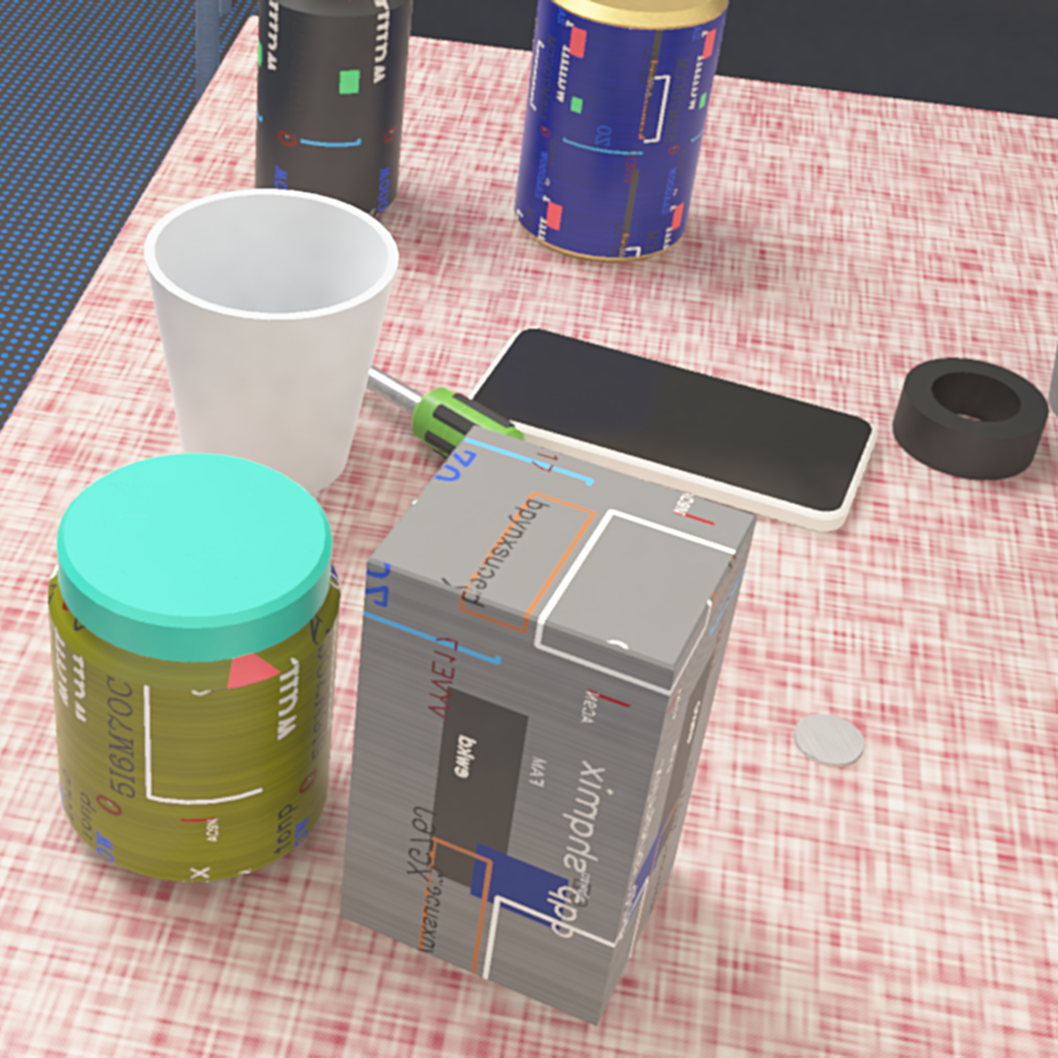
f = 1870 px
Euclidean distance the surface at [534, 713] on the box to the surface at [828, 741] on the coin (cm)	17.1
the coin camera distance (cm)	56
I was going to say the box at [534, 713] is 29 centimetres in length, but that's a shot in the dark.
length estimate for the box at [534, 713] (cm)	13.8
